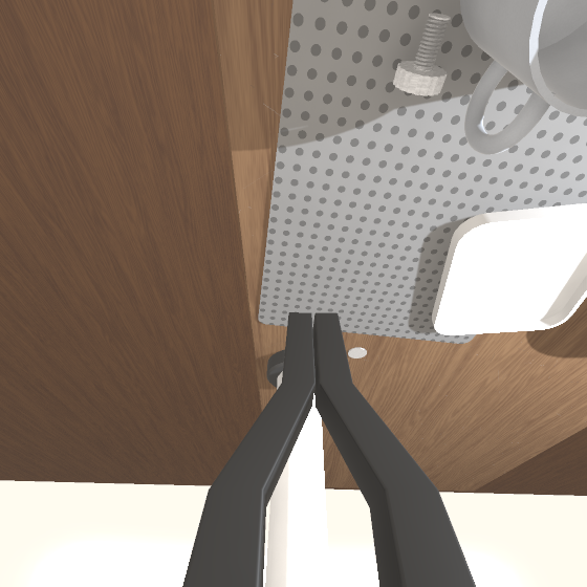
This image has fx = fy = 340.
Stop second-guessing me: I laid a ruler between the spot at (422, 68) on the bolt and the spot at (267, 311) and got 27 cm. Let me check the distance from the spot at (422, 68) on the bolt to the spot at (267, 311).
27 cm
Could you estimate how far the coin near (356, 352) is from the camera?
45.8 cm
